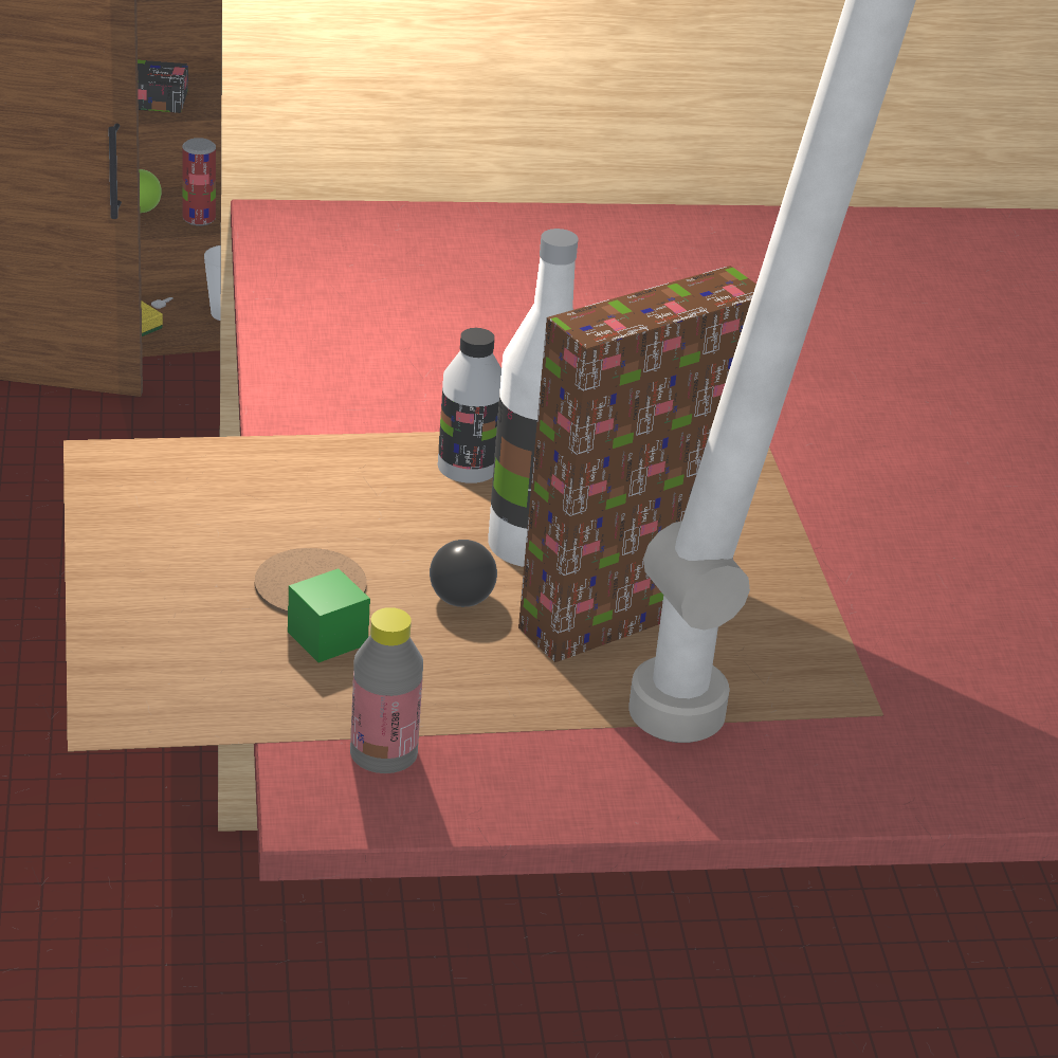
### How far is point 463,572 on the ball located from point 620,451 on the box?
0.19 meters

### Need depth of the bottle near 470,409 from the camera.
2.21 meters

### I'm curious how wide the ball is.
0.06 meters

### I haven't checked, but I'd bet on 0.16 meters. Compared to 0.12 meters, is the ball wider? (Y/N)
N

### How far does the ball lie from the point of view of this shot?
2.06 meters

